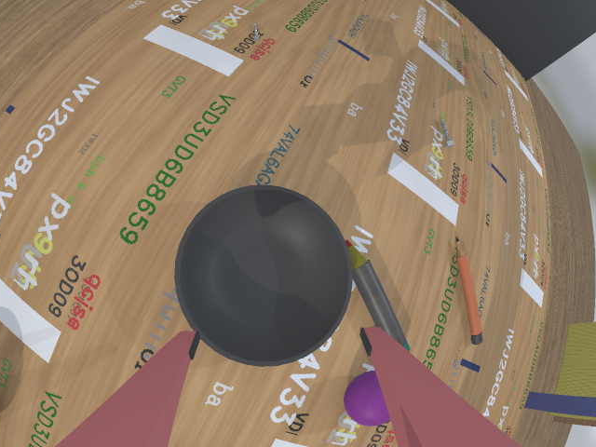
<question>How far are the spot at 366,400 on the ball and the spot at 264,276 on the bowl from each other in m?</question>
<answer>0.11 m.</answer>
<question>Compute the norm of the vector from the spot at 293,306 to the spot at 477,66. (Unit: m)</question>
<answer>0.574 m.</answer>
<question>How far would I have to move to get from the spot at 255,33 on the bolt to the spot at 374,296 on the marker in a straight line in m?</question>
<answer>0.268 m.</answer>
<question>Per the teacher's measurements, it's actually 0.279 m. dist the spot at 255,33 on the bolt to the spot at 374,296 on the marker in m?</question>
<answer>0.279 m.</answer>
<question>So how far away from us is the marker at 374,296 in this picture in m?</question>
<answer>0.204 m.</answer>
